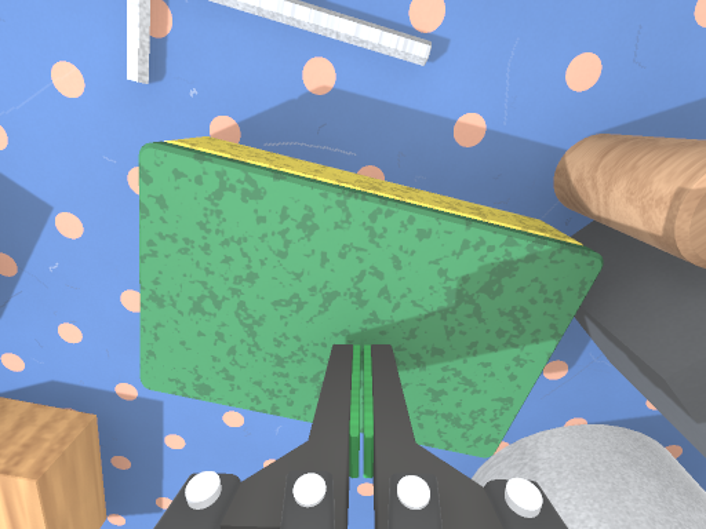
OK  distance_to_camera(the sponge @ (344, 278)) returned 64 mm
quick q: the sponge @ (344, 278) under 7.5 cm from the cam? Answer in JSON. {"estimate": true}
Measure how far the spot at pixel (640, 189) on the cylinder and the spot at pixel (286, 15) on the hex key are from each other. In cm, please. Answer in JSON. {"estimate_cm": 6.8}
